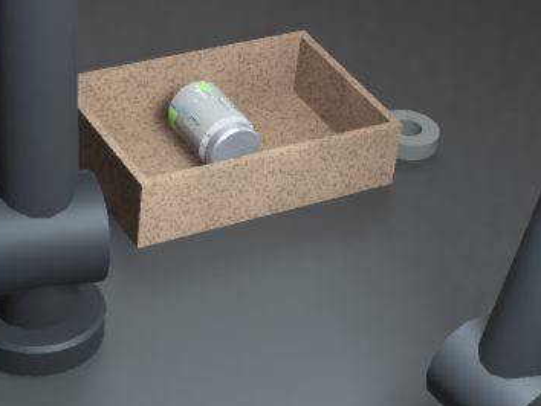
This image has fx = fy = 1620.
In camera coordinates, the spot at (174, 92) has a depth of 1.7 metres.
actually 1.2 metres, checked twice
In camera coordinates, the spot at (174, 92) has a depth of 1.2 metres.
